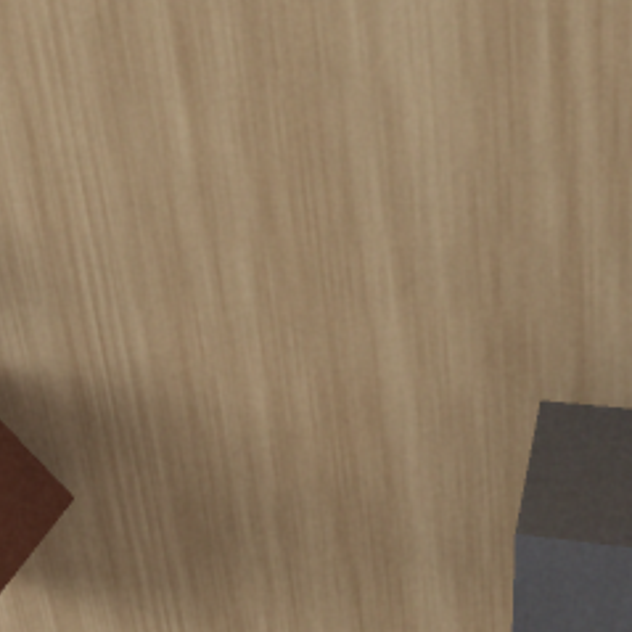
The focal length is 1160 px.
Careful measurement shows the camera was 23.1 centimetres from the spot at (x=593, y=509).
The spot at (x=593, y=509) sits 23.1 centimetres from the camera.
